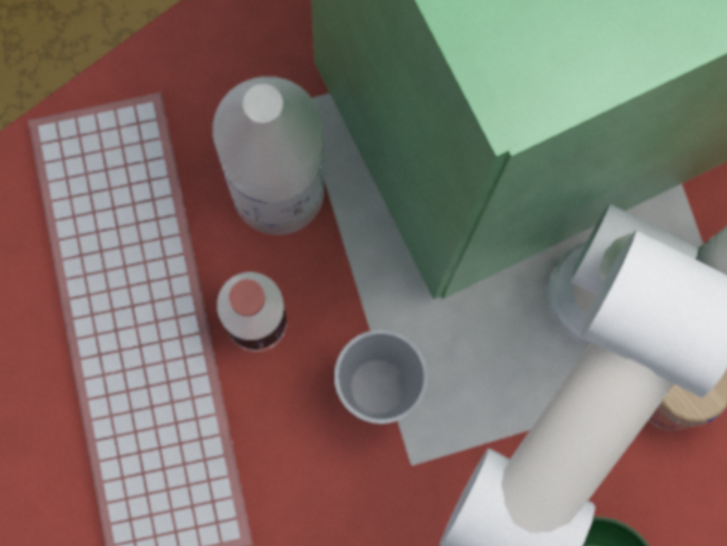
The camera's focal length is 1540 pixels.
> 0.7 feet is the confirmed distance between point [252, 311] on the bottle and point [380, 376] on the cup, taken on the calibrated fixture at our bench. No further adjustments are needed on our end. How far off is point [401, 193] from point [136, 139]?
1 foot
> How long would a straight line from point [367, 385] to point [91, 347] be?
It comes to 0.9 feet.
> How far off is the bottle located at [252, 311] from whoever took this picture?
4.6 feet.
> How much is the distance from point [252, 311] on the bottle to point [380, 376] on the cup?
0.7 feet
